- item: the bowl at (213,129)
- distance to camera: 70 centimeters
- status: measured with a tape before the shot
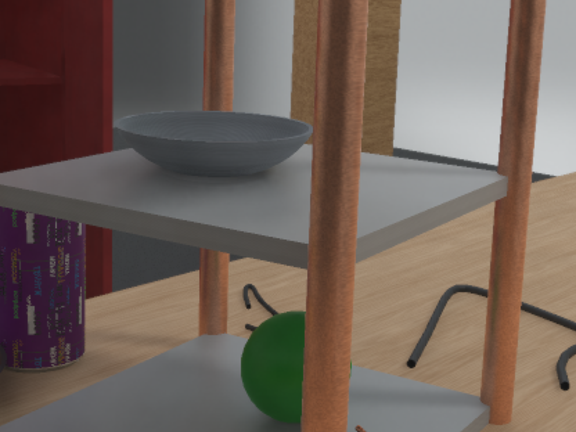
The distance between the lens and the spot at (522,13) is 64 centimeters.
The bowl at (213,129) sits 70 centimeters from the camera.
